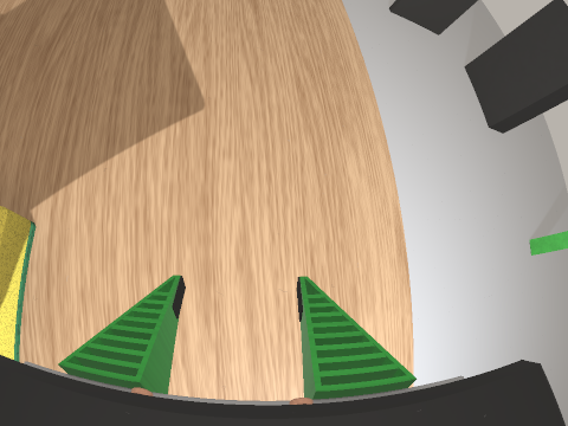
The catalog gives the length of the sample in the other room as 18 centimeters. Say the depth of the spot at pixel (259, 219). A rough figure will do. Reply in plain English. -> The camera is 18 centimeters from the spot at pixel (259, 219).
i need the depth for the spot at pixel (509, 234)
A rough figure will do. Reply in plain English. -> The camera is 164 centimeters from the spot at pixel (509, 234).
